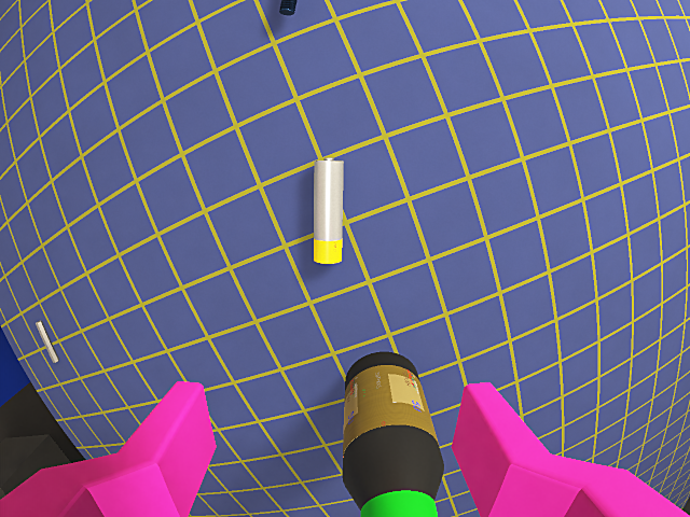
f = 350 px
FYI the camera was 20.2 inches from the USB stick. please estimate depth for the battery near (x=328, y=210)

About 6.5 inches.

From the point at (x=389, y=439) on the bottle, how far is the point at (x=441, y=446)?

About 4.8 inches.

